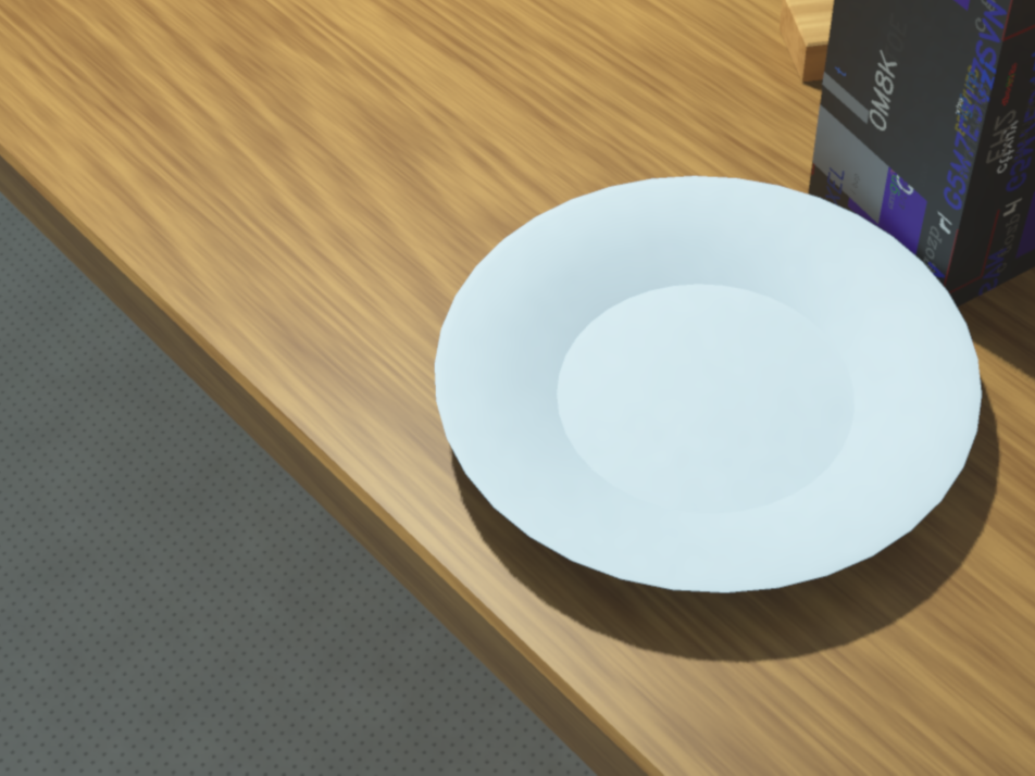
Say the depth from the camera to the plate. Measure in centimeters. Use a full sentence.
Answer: In camera coordinates, the plate has a depth of 44.4 centimeters.
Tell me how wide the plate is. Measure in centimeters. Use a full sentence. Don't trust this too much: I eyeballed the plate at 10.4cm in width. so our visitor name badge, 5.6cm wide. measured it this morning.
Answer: The width of the plate is 14.6 centimeters.
